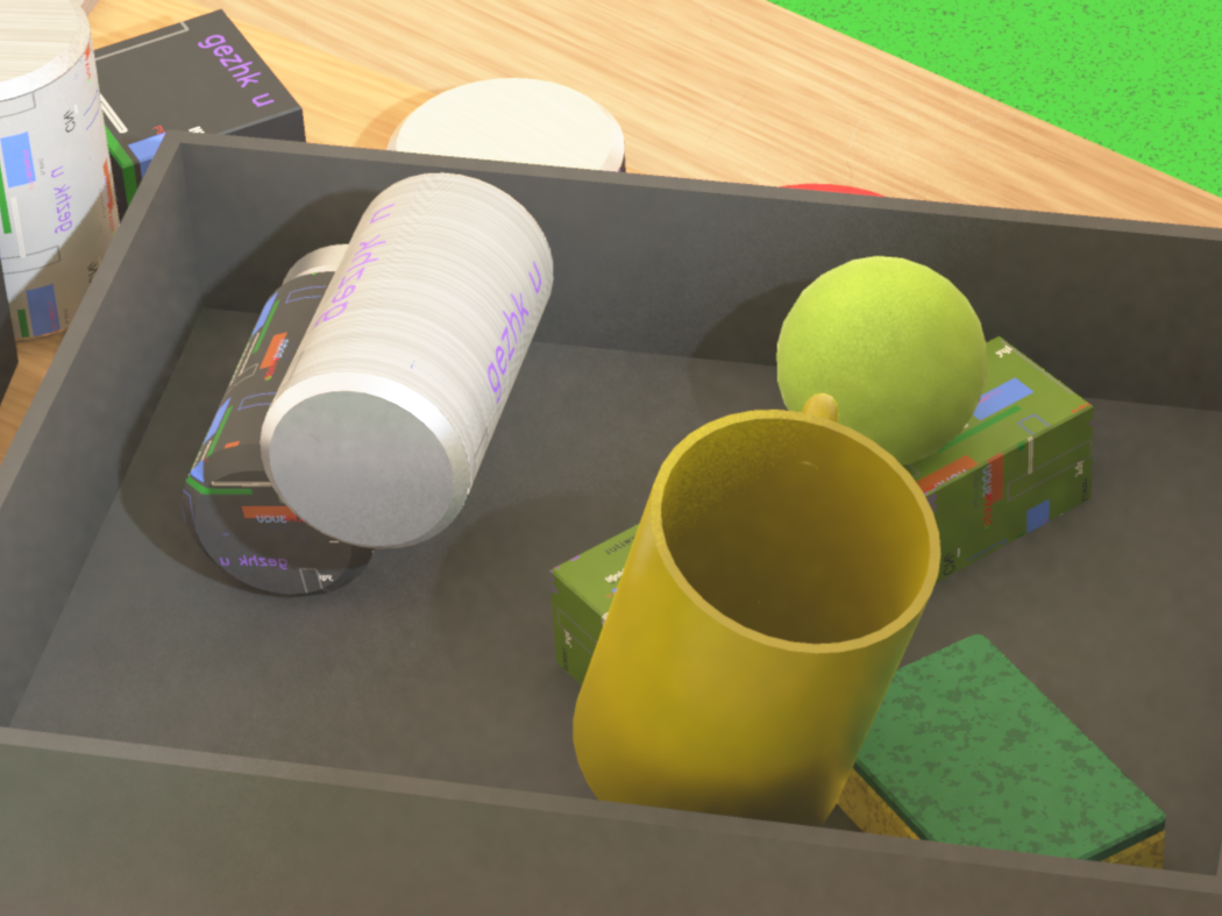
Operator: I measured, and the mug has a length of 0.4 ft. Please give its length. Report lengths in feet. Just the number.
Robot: 0.4
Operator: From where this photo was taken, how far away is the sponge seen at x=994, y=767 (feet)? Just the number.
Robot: 4.3
